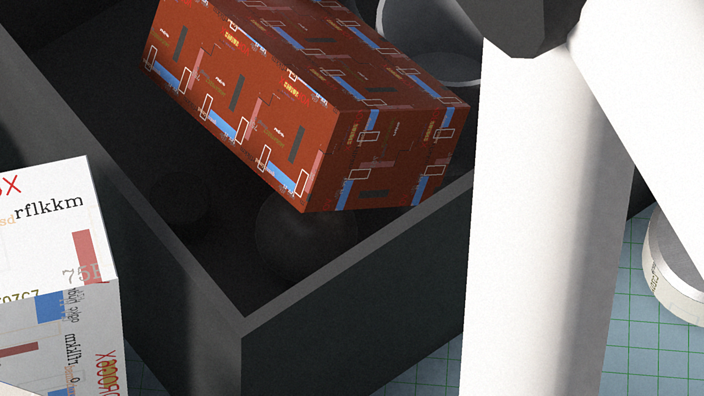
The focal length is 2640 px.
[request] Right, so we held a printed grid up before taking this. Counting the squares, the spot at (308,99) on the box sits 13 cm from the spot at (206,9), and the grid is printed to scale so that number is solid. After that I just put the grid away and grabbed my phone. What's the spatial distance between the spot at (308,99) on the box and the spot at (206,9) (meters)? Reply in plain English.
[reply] Straight line: 0.13 metres.
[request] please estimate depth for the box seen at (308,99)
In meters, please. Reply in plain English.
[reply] 1.86 metres from the camera.
